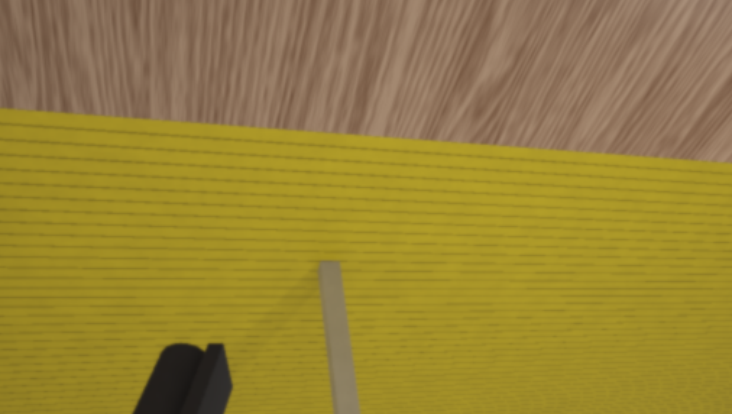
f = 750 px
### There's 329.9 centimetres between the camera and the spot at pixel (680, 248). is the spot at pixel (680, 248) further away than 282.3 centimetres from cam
Yes.

